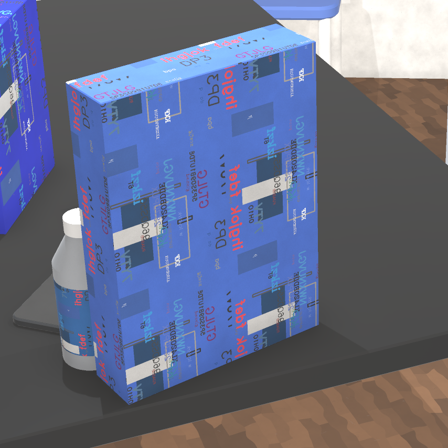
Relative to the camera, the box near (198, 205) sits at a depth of 1.08 m.
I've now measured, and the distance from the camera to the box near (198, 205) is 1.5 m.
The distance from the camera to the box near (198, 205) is 1.5 m.
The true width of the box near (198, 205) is 0.29 m.
